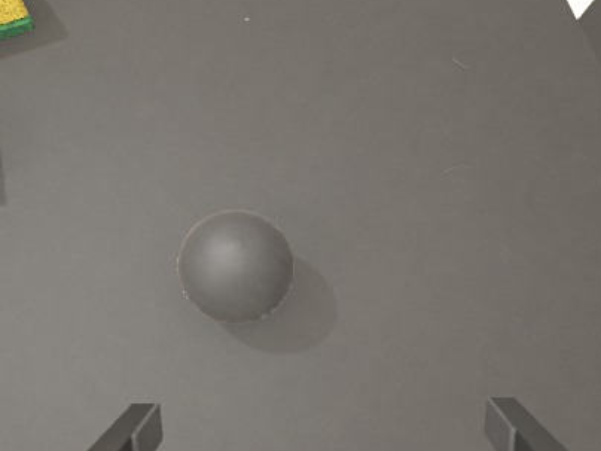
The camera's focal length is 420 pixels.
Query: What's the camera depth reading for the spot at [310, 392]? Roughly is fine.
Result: 16 centimetres
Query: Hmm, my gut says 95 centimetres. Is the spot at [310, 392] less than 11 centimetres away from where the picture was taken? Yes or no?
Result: no
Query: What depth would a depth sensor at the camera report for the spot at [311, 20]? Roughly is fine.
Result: 26 centimetres
